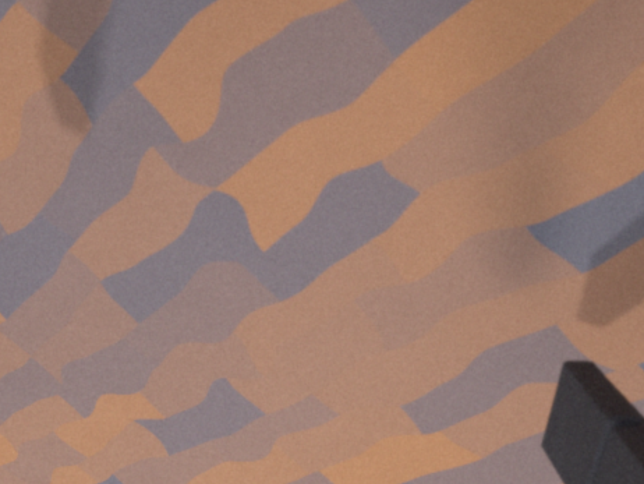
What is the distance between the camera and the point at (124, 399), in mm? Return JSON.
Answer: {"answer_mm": 169}
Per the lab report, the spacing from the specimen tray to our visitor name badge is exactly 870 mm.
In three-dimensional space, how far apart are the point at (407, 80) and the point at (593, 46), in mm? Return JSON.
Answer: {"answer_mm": 27}
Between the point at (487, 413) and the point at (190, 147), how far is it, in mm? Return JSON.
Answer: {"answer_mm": 89}
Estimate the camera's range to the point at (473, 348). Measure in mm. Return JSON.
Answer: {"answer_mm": 130}
